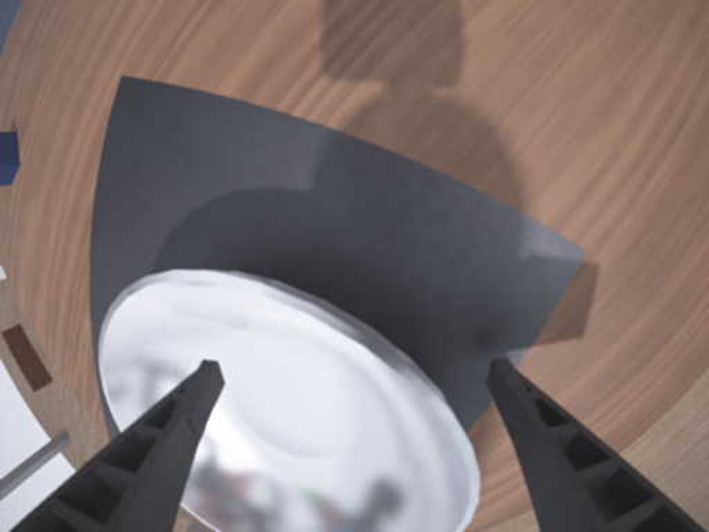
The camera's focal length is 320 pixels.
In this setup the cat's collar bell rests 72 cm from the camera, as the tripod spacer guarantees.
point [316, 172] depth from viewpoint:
11.6 cm.
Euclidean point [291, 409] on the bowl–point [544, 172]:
15.1 cm.
